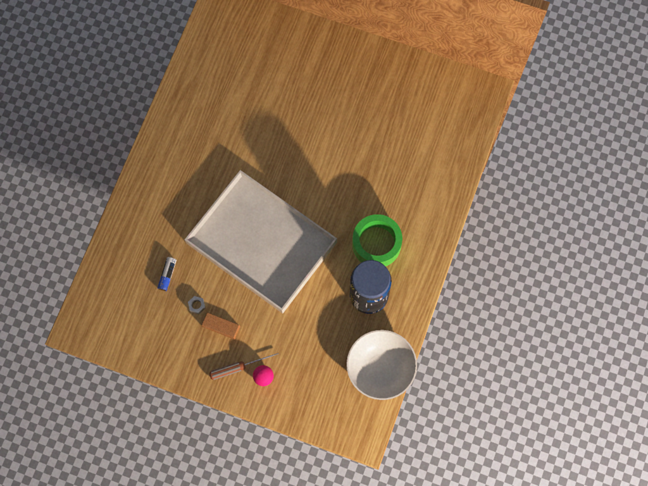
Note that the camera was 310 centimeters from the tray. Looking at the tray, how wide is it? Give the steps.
Depth = 310.0 cm (from the question)
Opposite edges: (212, 205), (310, 276)
Apparent size = √((310 − 212)² + (276 − 205)²) = 121 px
Focal length ≈ 1080 px
Physical size = depth × apparent size ÷ focal length = 310.0 × 121 ÷ 1080 = 34.7 cm
